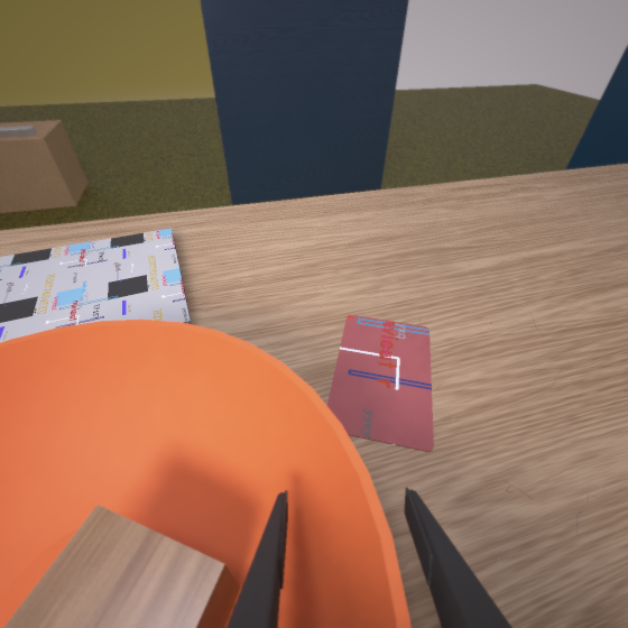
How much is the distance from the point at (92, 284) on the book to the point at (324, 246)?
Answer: 0.177 metres
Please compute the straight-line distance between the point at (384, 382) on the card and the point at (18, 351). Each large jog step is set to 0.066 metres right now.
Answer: 0.165 metres
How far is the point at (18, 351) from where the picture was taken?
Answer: 0.131 metres
